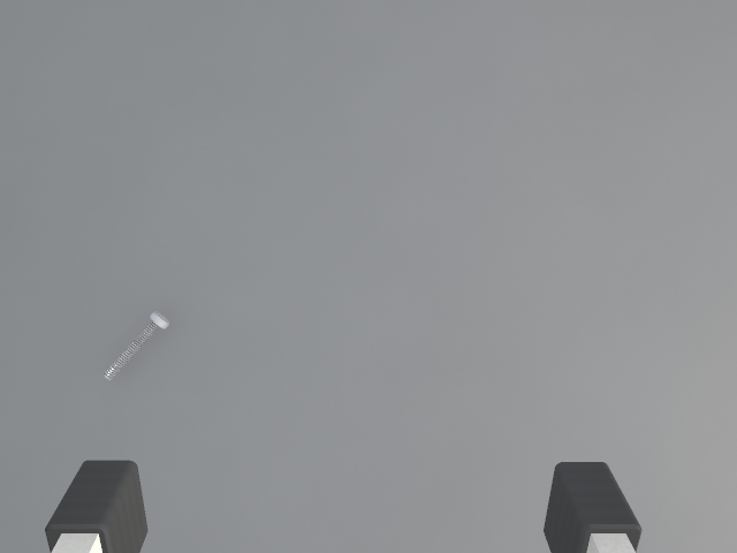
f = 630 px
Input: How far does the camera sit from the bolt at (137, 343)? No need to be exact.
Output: about 0.18 m
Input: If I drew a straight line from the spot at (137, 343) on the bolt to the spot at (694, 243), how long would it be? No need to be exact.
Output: about 0.17 m
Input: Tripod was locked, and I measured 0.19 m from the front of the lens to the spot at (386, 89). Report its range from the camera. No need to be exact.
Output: 0.19 m
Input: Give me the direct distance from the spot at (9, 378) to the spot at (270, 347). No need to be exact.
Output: about 0.08 m
